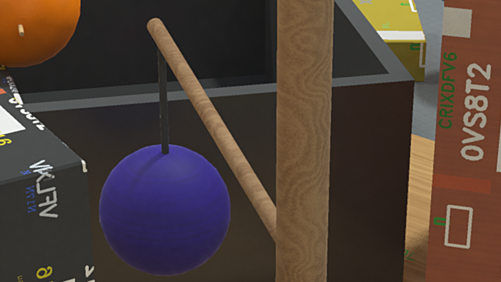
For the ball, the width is 0.055 meters.
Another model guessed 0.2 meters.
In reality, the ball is 0.055 meters wide.
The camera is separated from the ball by 0.587 meters.
